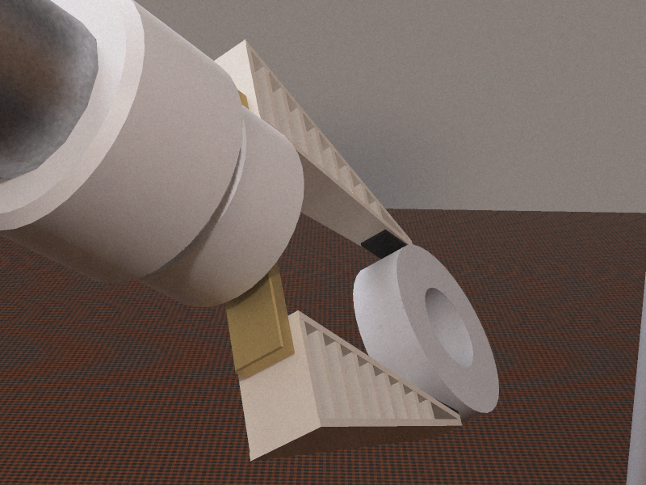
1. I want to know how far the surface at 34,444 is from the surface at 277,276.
approximately 200.7 cm
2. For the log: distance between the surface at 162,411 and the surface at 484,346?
approximately 200.6 cm
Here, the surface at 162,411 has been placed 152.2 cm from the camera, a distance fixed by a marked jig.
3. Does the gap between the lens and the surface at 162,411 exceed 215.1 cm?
nope
